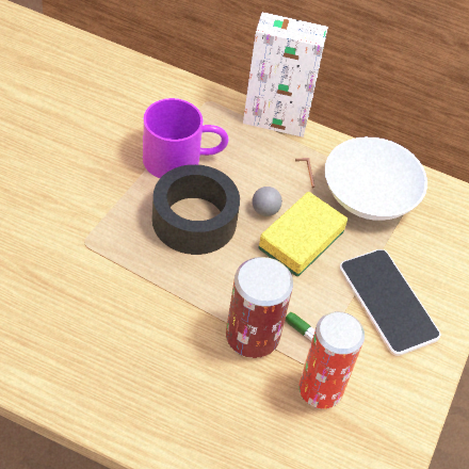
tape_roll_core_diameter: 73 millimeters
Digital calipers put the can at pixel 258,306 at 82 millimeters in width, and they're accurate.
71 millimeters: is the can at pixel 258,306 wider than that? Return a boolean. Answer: True
